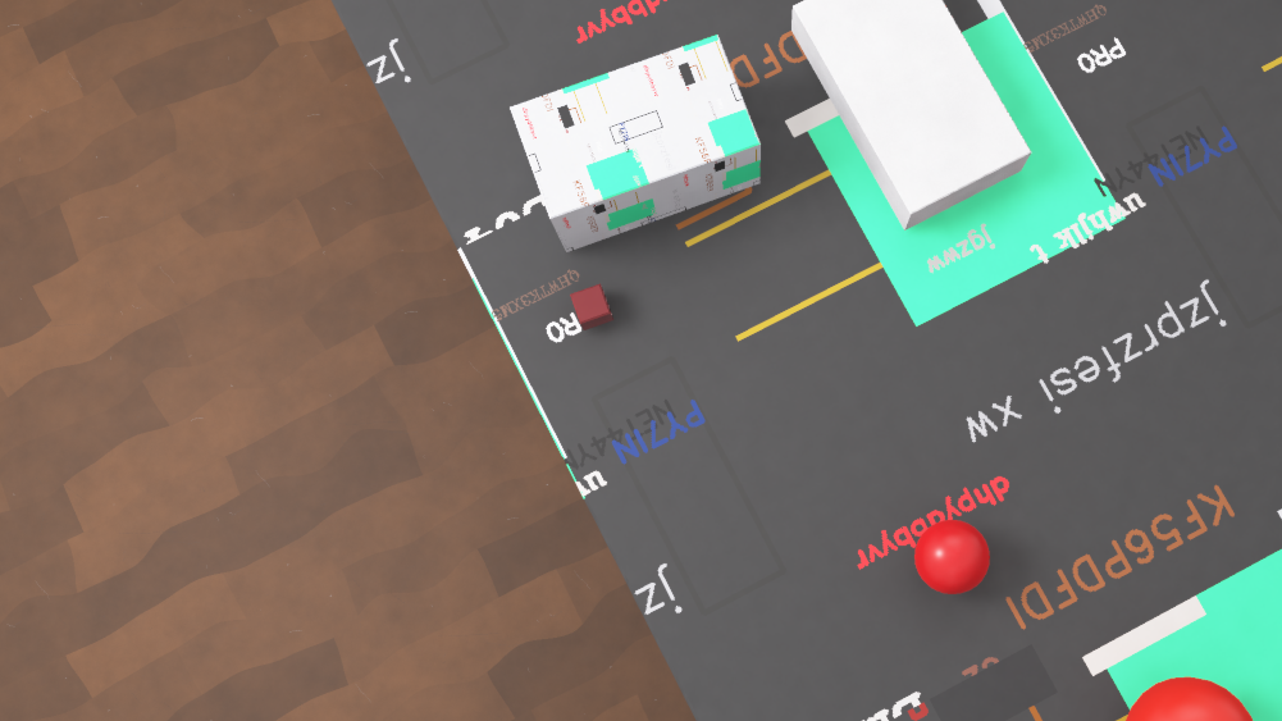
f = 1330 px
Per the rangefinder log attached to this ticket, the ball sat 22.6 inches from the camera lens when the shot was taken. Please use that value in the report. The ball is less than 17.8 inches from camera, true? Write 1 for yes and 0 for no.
0
